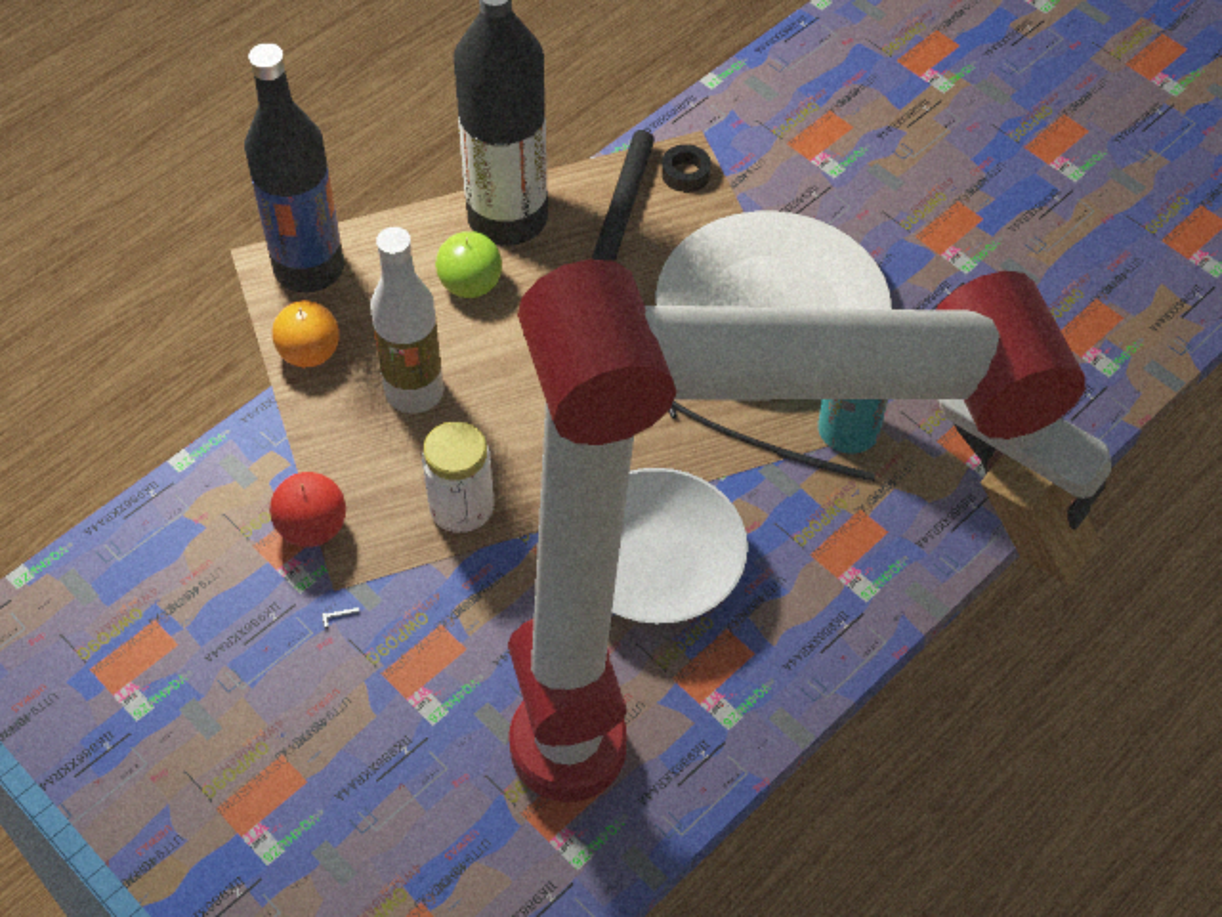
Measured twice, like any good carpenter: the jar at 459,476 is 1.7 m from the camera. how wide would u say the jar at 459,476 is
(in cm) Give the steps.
Distance = 170.0 cm (from the question)
Edge pixels: (426, 480), (490, 474)
Size in pixels = √((490 - 426)² + (480 - 474)²) = 64 px
Focal length ≈ 1790 px
True size = distance · size in pixels / focal length = 170.0 · 64 / 1790 = 6.1 cm
